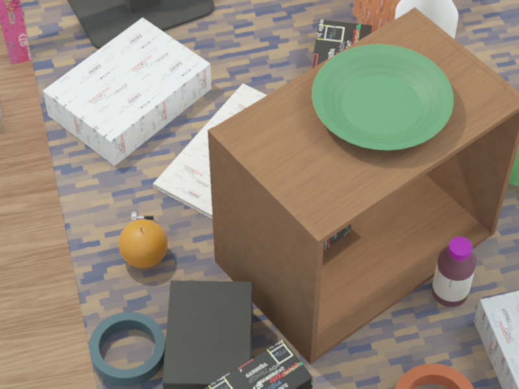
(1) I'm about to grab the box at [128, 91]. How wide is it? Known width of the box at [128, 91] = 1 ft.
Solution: 1 ft
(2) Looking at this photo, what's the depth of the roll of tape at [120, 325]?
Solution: approx. 7.3 ft
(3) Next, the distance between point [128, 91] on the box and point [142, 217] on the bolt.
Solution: approx. 1 ft
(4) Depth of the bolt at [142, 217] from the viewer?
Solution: approx. 7.8 ft
